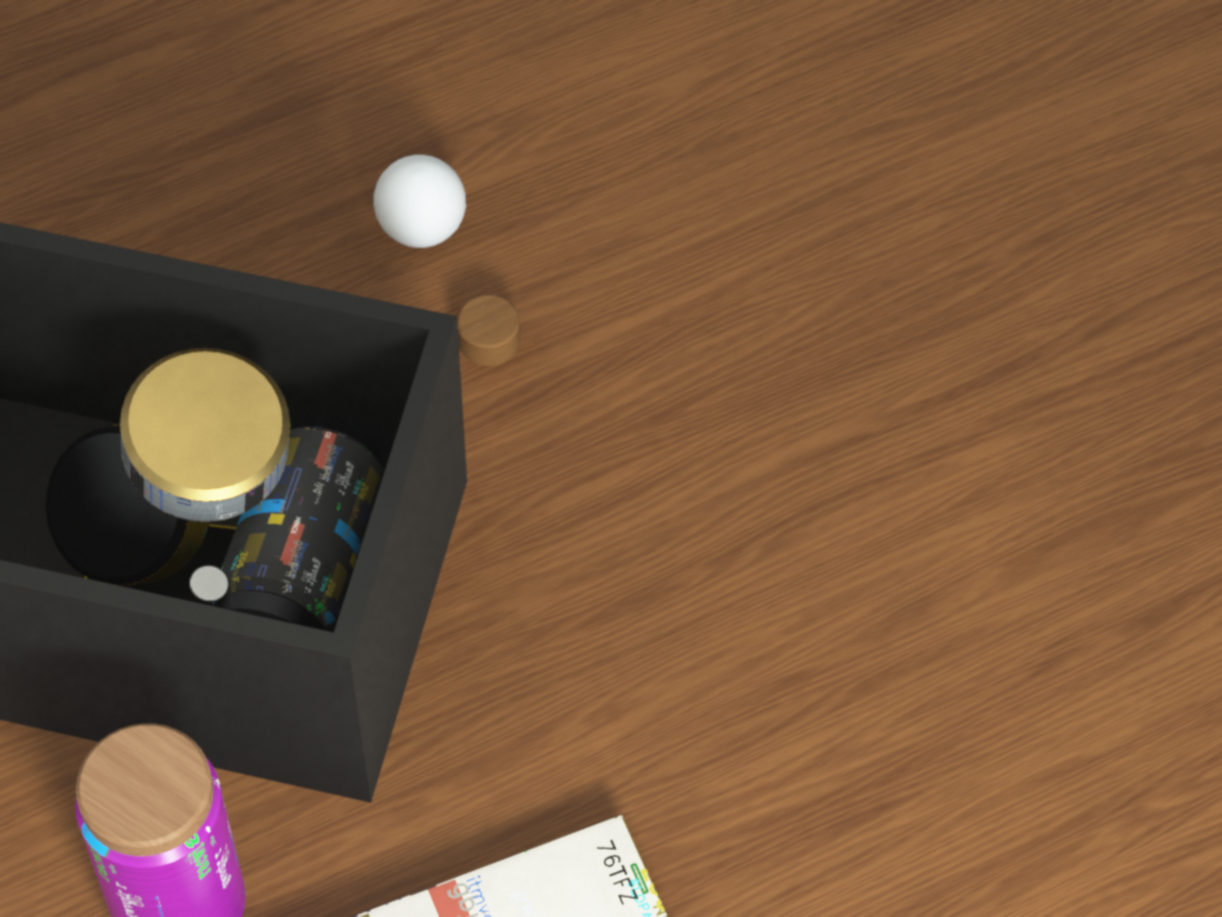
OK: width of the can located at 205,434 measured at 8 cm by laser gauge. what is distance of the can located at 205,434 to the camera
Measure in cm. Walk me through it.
True size: about 8.0 cm (your figure)
Edge pixels: (120, 435), (288, 435)
Size in pixels = 288 - 120 = 168 px
Focal length: about 3060 px
Depth = focal length * true size / size in pixels = 3060 * 8.0 / 168 = 145.7 cm
